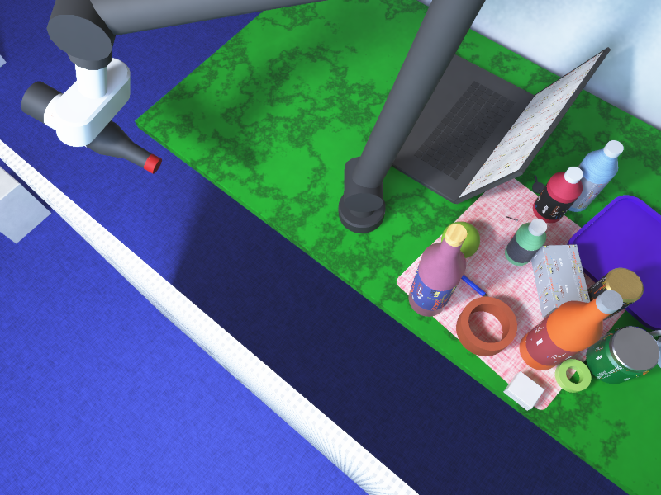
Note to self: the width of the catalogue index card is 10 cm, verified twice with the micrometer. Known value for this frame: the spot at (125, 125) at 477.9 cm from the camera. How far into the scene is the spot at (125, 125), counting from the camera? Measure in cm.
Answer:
477.9 centimeters
